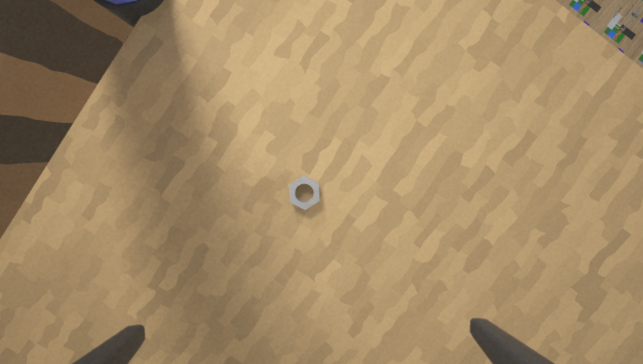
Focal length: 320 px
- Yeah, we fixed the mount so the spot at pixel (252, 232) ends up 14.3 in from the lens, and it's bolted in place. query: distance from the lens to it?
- 14.3 in
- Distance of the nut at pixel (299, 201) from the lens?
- 13.5 in
